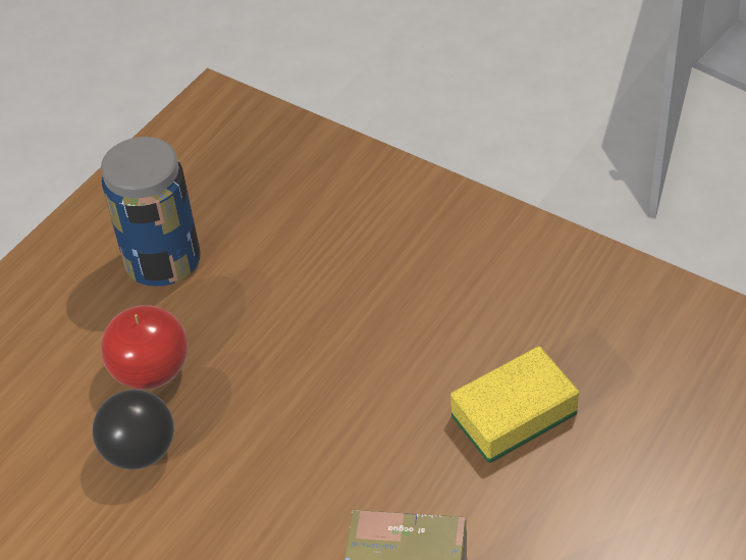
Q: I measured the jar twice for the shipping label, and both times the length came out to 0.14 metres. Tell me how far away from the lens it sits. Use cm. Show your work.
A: True size = 14.0 cm, as given
Edges: (132, 138), (169, 284)
Size in pixels = sqrt((169 - 132)**2 + (284 - 138)**2) = 151 px
Focal length ~ 1490 px
Depth = focal length * true size / size in pixels = 1490 * 14.0 / 151 = 138.1 cm
